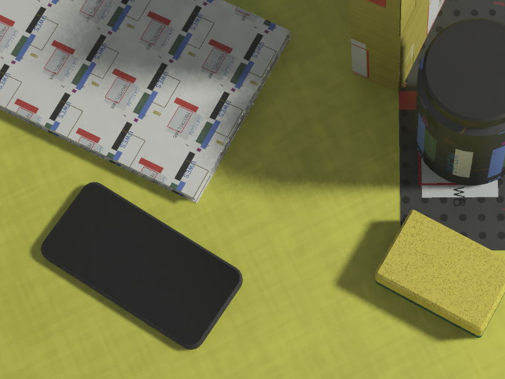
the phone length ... 15 centimetres.
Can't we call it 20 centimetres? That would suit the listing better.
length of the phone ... 15 centimetres.
